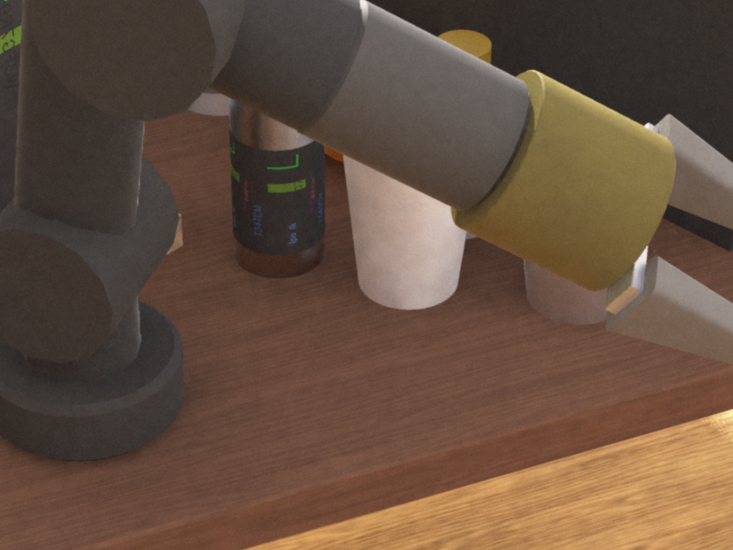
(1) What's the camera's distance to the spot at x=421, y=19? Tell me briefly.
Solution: About 133.4 cm from the camera.
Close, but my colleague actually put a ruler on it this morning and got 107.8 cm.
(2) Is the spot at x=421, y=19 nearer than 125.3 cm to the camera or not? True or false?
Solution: True
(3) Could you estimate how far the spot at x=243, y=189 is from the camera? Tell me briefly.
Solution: 96.2 cm.
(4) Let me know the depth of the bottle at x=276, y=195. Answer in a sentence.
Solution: It's 95.6 cm away.
